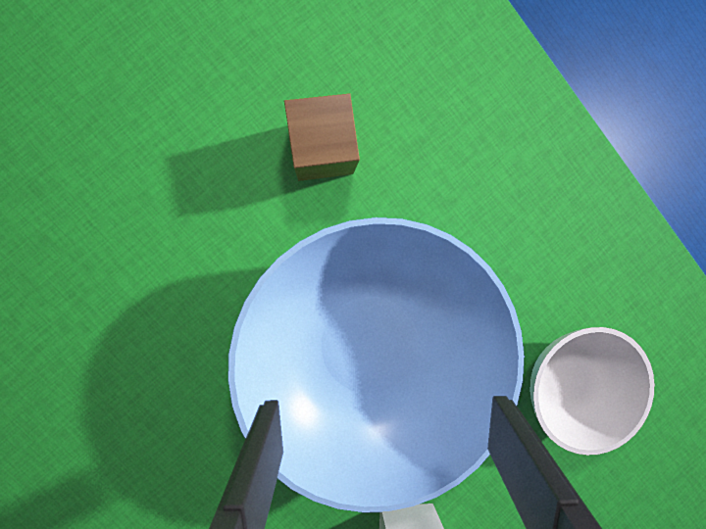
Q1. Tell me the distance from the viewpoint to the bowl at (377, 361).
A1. 21.6 cm

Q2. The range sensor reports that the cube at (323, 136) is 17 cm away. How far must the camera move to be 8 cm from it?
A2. 9 cm

